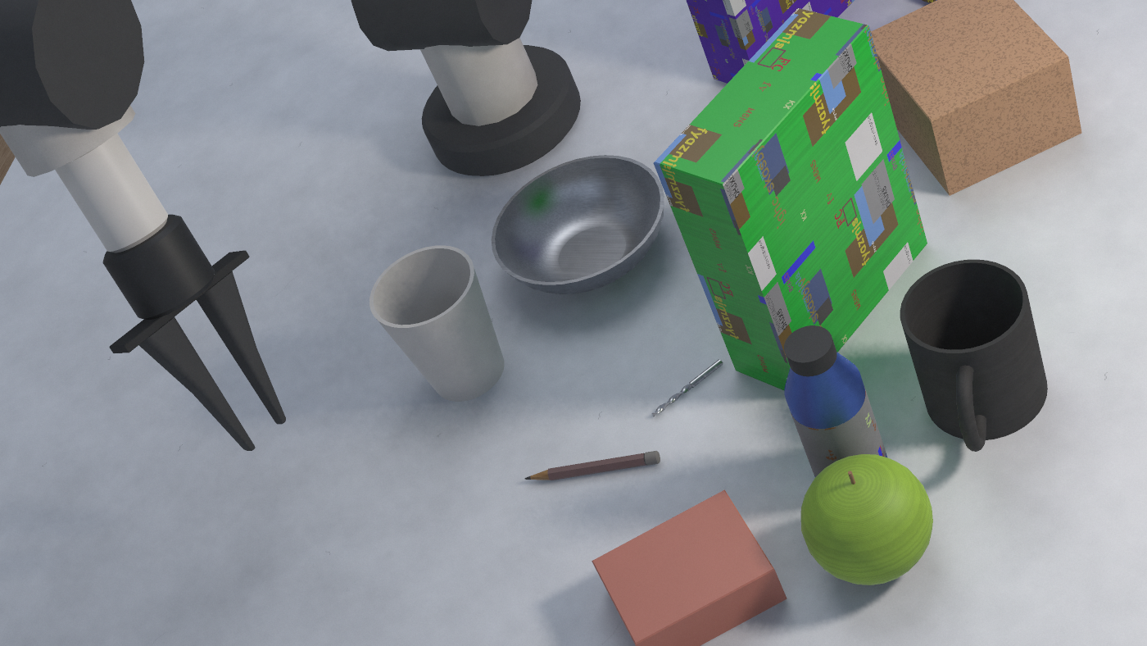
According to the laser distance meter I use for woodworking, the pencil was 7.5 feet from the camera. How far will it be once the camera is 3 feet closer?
Going by the figure you gave, it's 4.5 feet.
